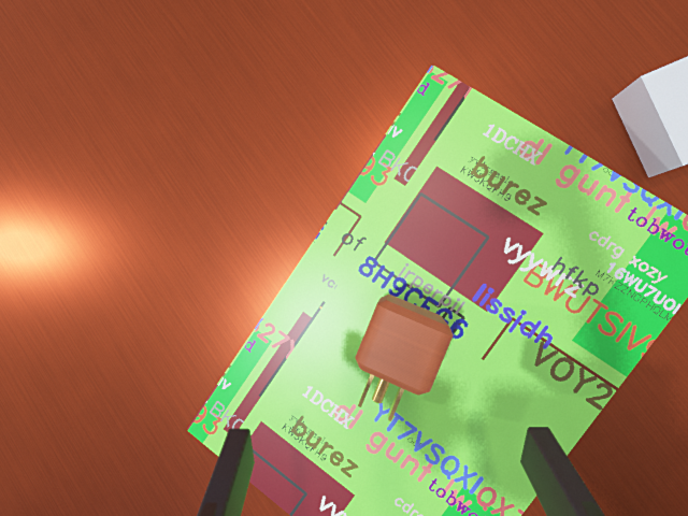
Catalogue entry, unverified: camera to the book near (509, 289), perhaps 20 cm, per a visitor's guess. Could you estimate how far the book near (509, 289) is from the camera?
17 cm
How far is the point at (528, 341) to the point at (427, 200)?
8 cm
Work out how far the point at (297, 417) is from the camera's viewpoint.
18 cm
